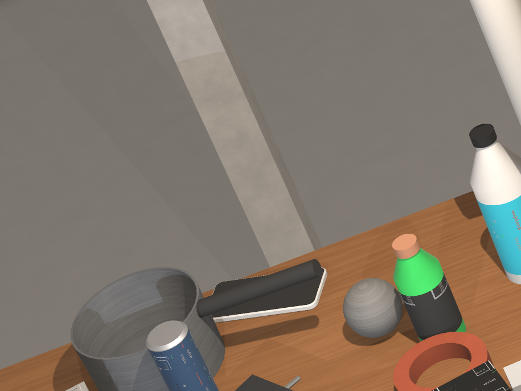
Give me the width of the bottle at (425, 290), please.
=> 0.2 feet
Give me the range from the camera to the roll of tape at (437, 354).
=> 9.3 feet
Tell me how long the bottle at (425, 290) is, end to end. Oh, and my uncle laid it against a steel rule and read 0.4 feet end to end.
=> 0.4 feet
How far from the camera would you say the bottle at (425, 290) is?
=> 8.7 feet
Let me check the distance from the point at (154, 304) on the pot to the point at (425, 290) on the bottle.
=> 1.3 feet
